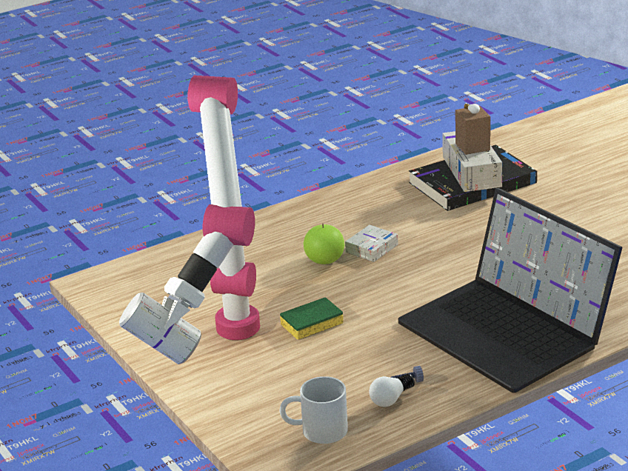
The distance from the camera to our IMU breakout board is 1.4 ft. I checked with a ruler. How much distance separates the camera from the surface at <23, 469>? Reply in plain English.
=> About 12.7 ft.
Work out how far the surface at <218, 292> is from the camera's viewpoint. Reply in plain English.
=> Close to 8.8 ft.
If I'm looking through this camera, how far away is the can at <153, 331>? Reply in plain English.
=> Close to 7.6 ft.
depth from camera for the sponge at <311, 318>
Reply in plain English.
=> It's about 8.9 ft away.
